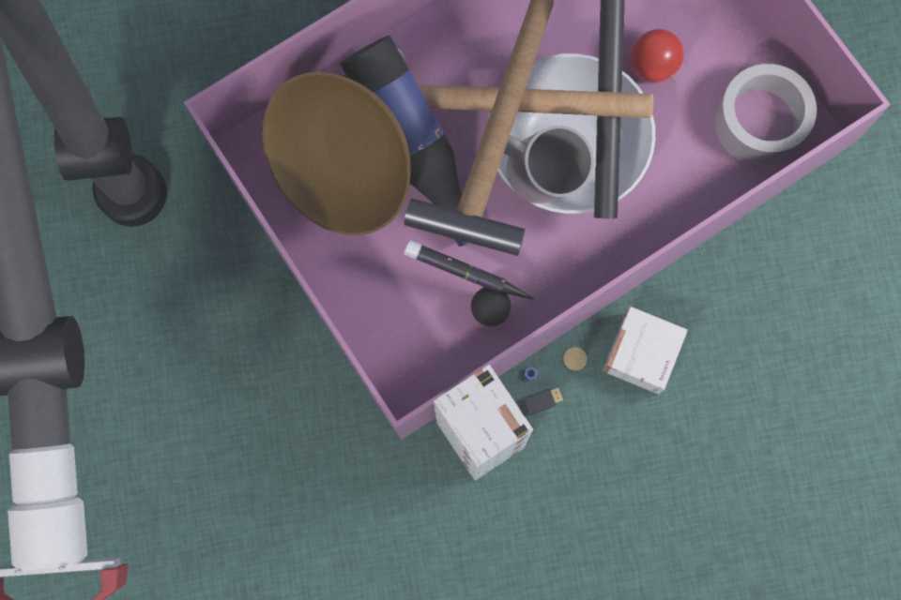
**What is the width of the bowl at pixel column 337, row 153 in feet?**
About 0.6 feet across.

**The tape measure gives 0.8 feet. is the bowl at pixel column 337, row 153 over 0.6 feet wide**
yes

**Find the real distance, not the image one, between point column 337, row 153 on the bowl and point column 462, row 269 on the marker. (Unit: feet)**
It comes to 0.8 feet.

